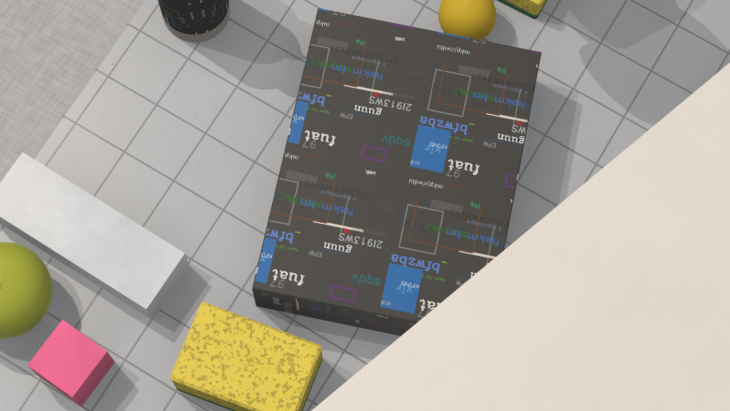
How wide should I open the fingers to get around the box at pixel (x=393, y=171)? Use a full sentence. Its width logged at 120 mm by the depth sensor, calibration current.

The true width of the box at pixel (x=393, y=171) is 120 mm.

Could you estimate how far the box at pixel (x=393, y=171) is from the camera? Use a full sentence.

The z-distance from the camera to the box at pixel (x=393, y=171) is 806 mm.

